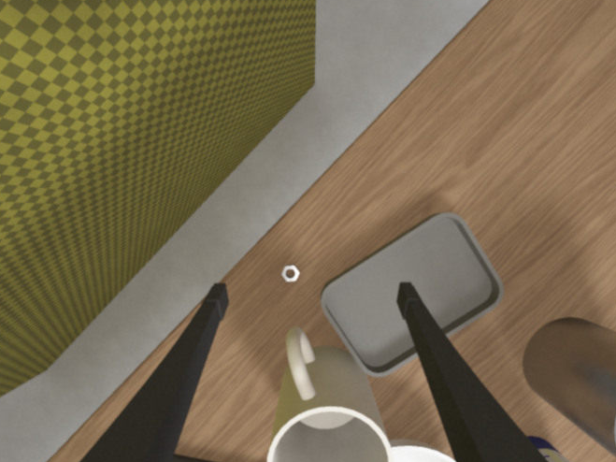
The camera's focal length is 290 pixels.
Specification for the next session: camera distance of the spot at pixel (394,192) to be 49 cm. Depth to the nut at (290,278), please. around 24.7 cm
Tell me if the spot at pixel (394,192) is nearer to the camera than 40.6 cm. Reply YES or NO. YES
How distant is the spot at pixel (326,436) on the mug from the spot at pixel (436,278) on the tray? around 16.4 cm
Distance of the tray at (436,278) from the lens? around 24.7 cm
